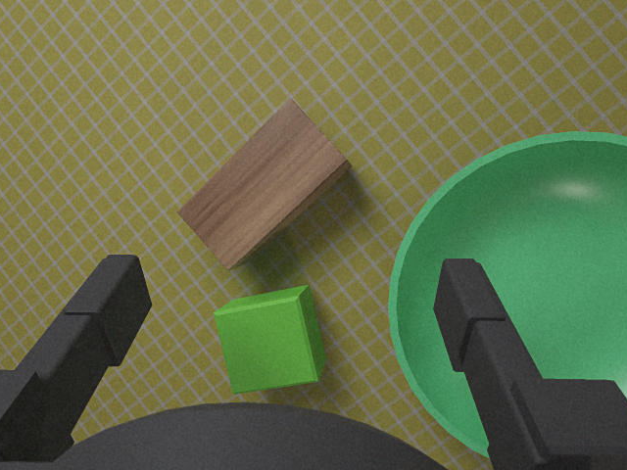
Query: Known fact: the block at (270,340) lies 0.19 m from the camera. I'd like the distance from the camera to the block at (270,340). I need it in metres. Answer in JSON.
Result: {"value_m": 0.19}
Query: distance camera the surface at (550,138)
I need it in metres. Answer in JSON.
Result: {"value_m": 0.159}
